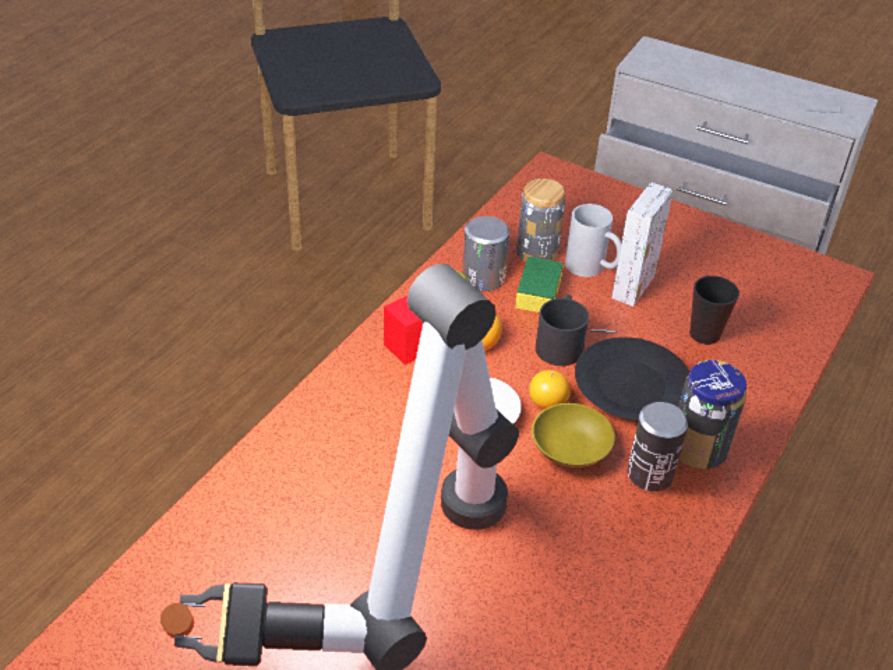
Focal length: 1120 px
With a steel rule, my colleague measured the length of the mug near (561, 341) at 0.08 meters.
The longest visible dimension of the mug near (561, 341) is 0.08 meters.
